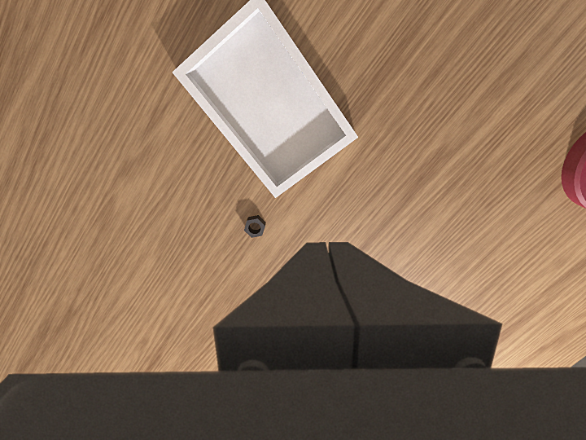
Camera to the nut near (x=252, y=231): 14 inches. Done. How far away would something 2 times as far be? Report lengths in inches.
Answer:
28 inches.
